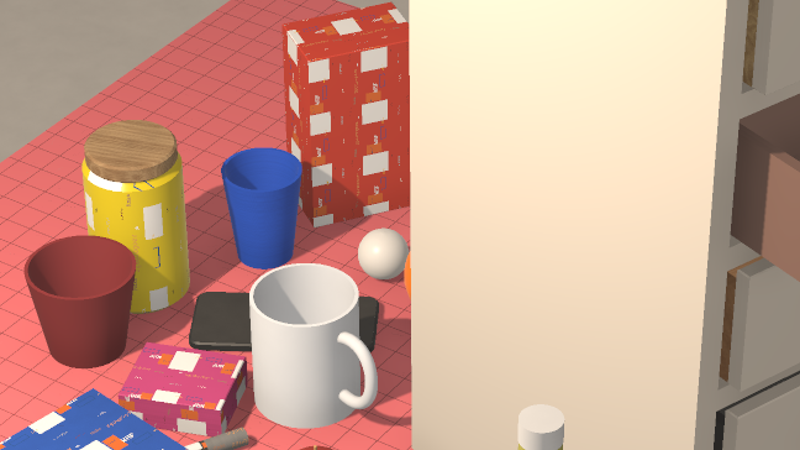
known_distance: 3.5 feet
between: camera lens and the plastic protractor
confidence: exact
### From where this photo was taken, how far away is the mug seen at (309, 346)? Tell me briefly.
Close to 6.9 feet.

